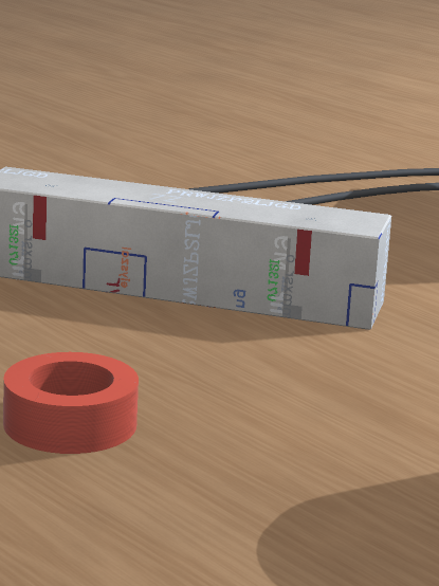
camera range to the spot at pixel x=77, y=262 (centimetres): 69.7
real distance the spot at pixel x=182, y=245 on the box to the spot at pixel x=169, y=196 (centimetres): 3.1
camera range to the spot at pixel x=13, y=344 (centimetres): 63.3
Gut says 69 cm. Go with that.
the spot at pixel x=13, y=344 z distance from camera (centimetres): 63.3
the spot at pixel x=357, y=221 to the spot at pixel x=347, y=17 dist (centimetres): 85.6
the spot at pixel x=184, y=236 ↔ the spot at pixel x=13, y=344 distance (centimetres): 9.8
